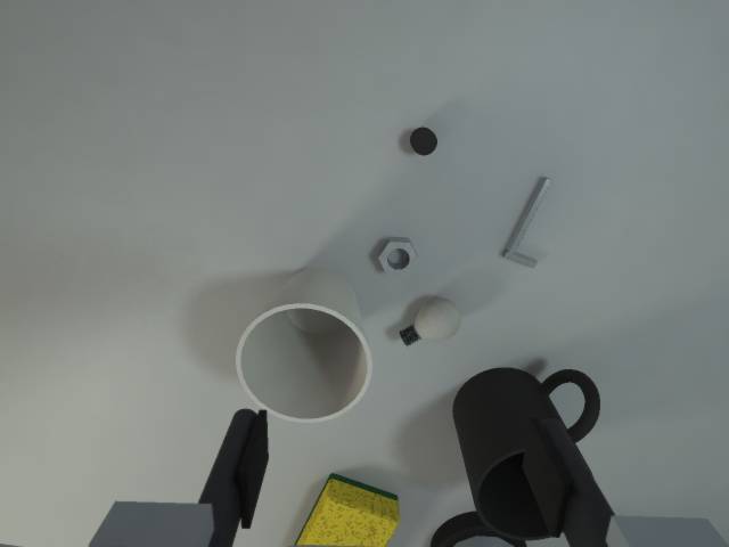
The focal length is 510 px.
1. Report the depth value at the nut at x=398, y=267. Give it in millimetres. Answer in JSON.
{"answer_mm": 379}
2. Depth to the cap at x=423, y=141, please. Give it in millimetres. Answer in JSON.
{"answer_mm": 340}
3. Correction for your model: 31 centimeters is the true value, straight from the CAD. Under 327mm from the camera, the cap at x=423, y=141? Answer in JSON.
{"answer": true}
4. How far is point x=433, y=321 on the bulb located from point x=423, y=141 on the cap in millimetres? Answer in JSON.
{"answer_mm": 116}
